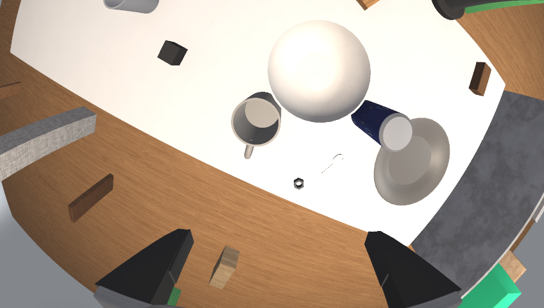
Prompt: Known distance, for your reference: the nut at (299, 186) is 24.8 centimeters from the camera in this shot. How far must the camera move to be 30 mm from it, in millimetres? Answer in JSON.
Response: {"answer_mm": 218}

